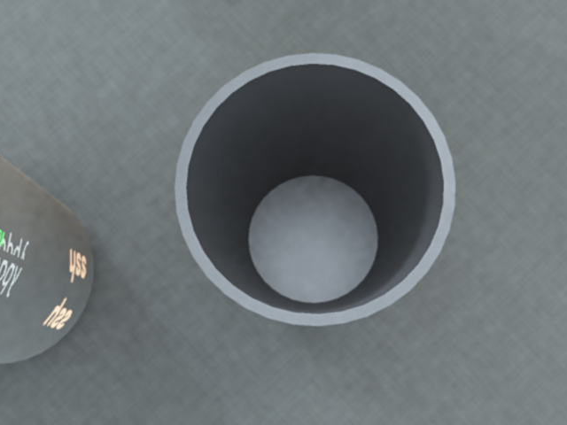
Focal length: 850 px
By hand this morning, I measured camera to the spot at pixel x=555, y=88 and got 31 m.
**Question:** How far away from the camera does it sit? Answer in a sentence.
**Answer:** 31 m can't be right. It looks like about 31.2 cm.

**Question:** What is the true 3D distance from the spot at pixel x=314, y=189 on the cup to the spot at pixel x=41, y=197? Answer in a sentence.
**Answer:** They're about 9.6 cm apart.

